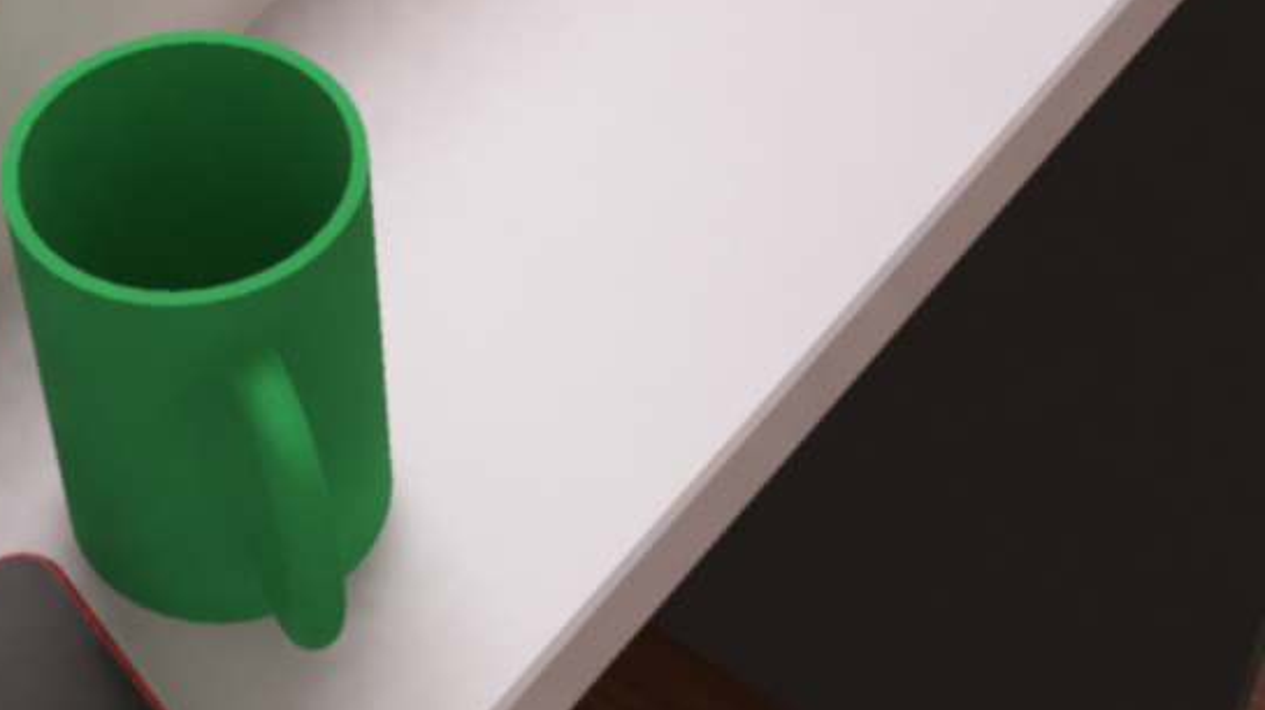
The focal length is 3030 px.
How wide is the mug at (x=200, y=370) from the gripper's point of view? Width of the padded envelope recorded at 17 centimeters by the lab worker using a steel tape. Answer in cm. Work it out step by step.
Depth ≈ 56.3 cm
Opposite edges: (36, 356), (381, 331)
Size in pixels = √((381 - 36)² + (356 - 331)²) = 346 px
Real size = depth · size in pixels / focal length = 56.3 · 346 / 3030 = 6.4 cm
